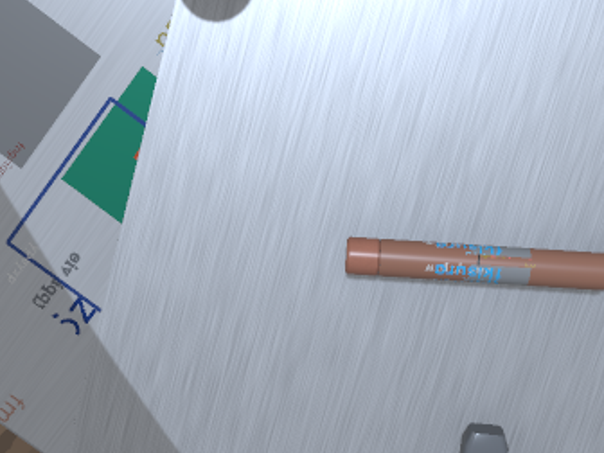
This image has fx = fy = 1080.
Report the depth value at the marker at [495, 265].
The camera is 44.7 centimetres from the marker at [495, 265].
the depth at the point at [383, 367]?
Maybe 47.3 centimetres.
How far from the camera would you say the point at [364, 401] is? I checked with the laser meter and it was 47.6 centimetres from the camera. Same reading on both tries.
I'll go with the given 47.6 centimetres.
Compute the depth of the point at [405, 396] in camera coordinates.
The camera is 47.5 centimetres from the point at [405, 396].
